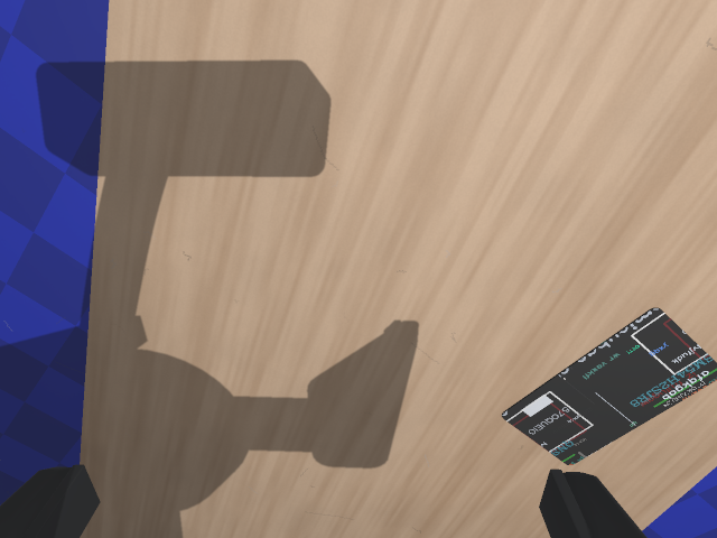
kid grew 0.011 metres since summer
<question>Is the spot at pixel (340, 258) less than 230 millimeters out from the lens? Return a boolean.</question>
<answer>True</answer>
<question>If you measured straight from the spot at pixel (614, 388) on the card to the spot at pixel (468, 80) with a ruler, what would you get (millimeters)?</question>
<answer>155 millimeters.</answer>
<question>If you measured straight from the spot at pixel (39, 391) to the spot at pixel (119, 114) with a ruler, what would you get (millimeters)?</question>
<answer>159 millimeters.</answer>
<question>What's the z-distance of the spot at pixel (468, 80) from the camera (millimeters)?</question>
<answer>143 millimeters.</answer>
